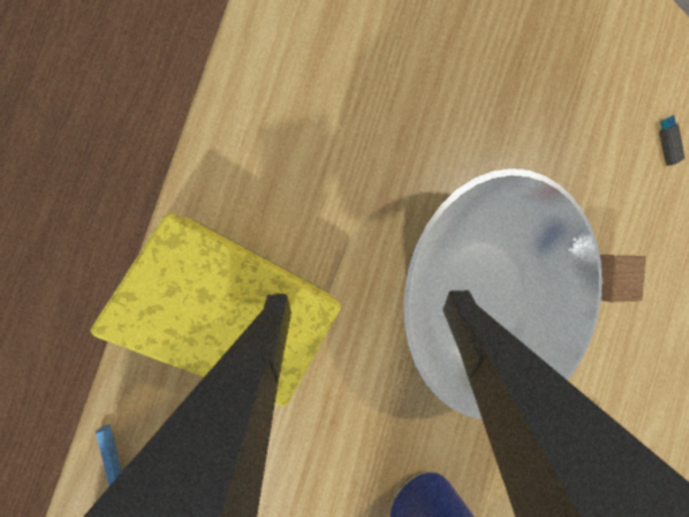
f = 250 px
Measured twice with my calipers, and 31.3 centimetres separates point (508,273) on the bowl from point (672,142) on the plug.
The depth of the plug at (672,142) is 33 centimetres.
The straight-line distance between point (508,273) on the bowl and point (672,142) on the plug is 31.3 centimetres.
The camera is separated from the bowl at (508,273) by 27.2 centimetres.
